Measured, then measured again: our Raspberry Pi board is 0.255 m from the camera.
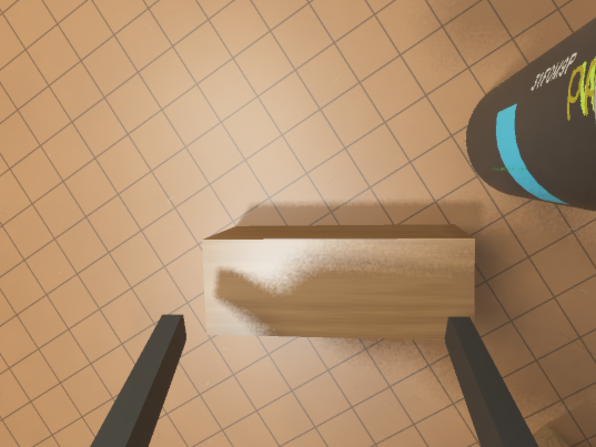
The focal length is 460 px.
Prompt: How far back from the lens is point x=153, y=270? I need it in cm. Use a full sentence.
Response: The distance from the camera to point x=153, y=270 is 24.3 centimeters.

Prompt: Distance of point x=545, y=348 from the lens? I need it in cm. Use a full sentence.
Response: Point x=545, y=348 has a depth from the camera of 21.4 centimeters.

